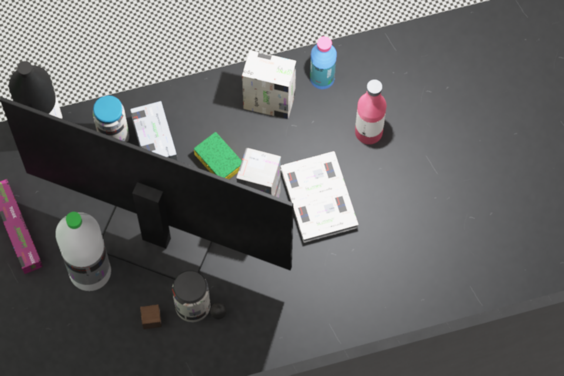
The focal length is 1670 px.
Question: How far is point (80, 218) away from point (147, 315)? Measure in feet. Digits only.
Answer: 1

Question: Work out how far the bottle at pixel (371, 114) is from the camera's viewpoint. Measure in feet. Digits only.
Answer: 11.4

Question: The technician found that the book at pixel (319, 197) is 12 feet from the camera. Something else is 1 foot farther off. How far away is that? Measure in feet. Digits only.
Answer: 13

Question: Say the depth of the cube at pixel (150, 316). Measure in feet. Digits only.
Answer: 11.6

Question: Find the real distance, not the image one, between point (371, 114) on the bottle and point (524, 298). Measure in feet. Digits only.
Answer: 1.7

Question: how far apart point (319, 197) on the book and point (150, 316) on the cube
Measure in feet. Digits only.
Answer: 1.5

